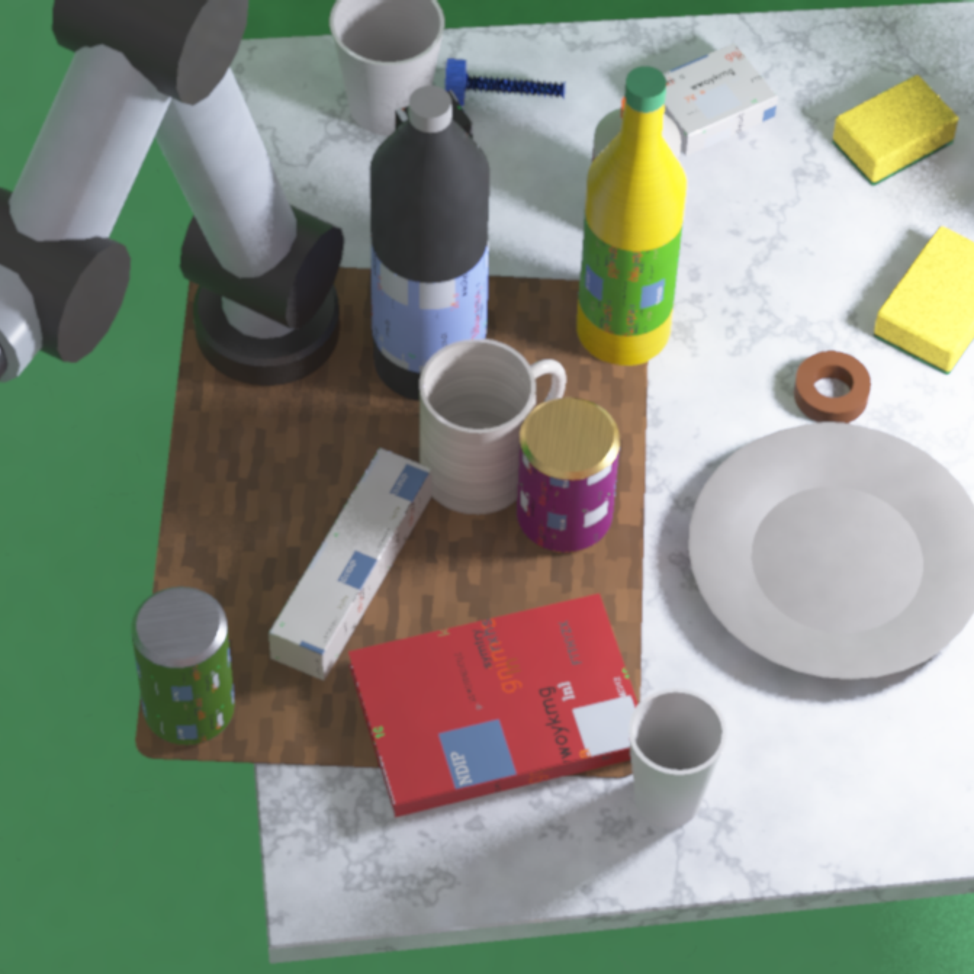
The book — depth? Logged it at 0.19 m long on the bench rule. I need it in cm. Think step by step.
Real span ≈ 19.0 cm (as stated)
Opposite edges: (370, 735), (625, 672)
Span in pixels = √((625 - 370)² + (735 - 672)²) = 263 px
Focal length ≈ 3200 px
Depth = focal length × real span / span in pixels = 3200 × 19.0 / 263 = 231.2 cm
